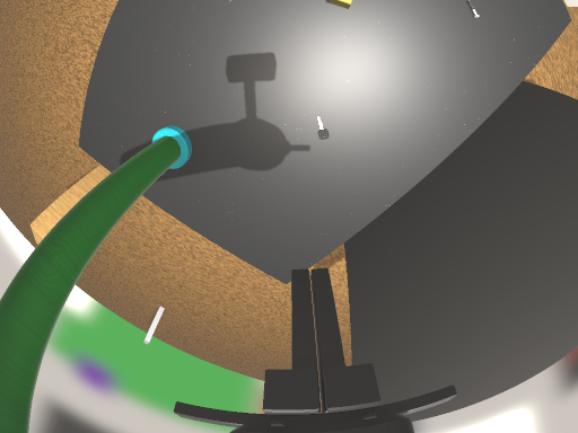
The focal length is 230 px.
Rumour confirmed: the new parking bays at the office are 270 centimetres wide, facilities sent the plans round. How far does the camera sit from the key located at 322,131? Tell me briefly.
Estimated at 38 centimetres.
